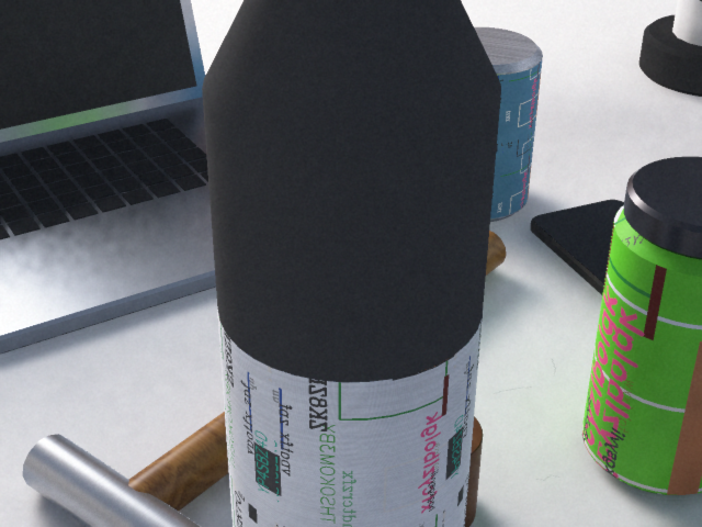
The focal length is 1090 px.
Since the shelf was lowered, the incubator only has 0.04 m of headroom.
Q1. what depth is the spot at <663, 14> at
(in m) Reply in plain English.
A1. In camera coordinates, the spot at <663, 14> has a depth of 1.064 m.

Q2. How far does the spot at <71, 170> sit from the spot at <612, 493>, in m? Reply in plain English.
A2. Going straight from the spot at <612, 493> to the spot at <71, 170> covers 0.431 m.

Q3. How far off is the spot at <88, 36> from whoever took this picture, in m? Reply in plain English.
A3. Relative to the camera, the spot at <88, 36> sits at a depth of 0.807 m.

